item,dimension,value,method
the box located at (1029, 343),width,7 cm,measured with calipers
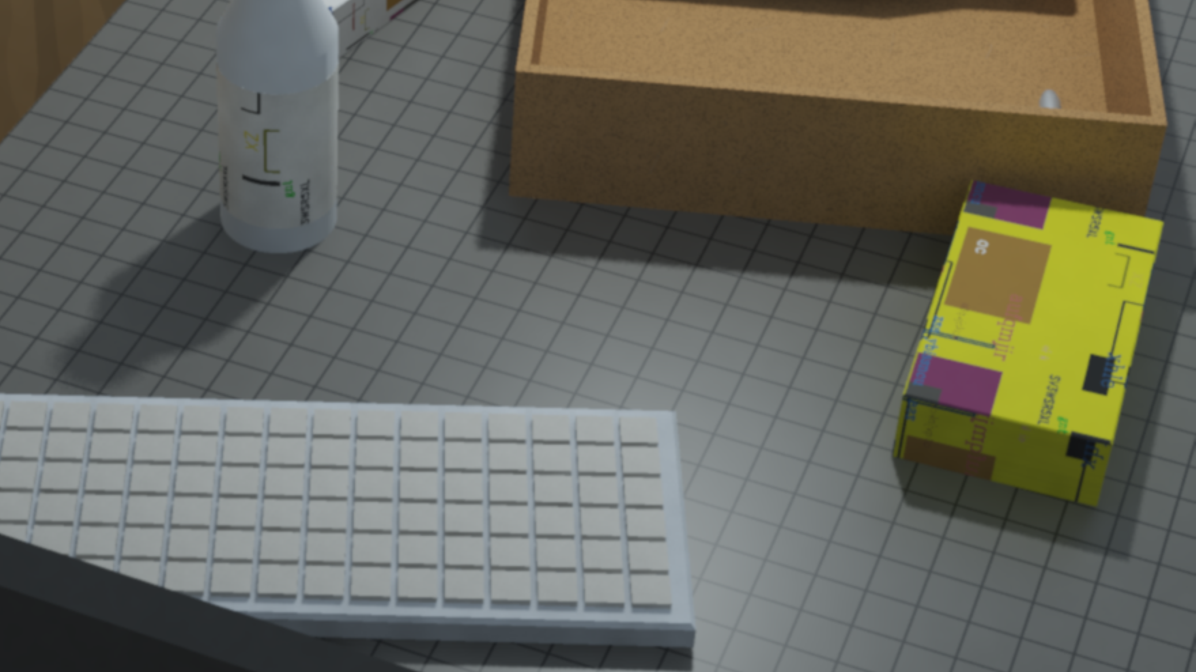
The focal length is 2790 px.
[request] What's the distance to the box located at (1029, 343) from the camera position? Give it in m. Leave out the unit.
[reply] 0.97
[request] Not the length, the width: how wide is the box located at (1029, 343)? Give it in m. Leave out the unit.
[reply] 0.07
